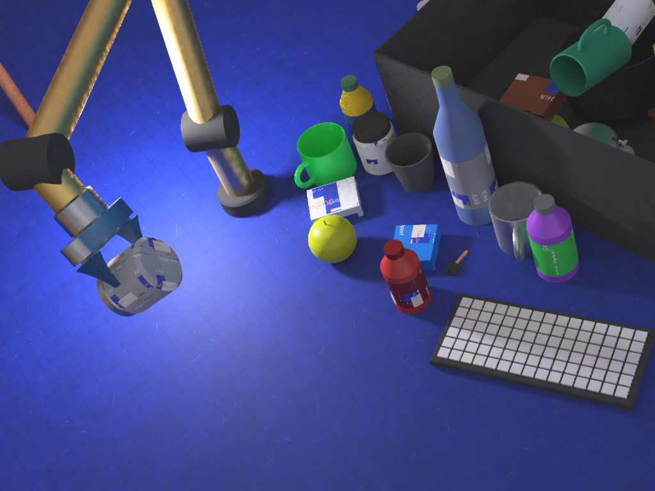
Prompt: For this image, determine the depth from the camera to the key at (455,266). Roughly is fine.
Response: Estimated at 1.7 meters.

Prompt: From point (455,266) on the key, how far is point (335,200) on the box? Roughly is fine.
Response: Close to 0.3 meters.

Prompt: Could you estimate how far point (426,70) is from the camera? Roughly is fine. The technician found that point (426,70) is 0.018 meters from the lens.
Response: 0.018 meters can't be right. It looks like about 1.9 meters.

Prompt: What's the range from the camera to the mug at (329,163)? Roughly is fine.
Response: 1.9 meters, roughly.

